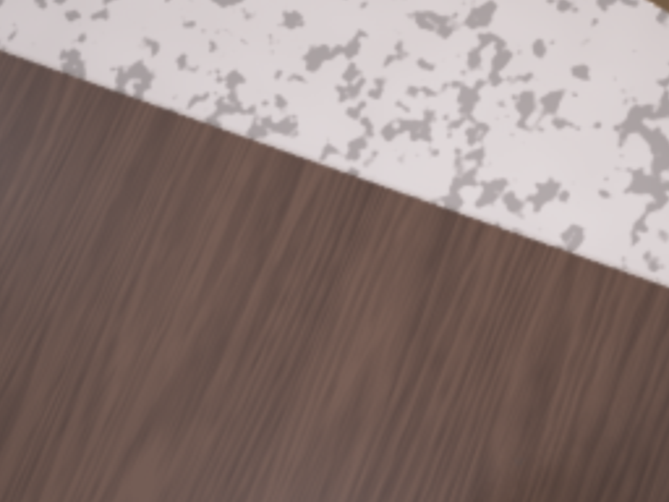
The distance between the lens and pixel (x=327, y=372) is 184 mm.
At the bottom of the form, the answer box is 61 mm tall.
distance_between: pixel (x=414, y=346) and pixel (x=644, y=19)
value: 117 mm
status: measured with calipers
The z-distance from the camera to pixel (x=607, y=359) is 162 mm.
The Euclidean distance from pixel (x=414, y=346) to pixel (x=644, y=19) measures 117 mm.
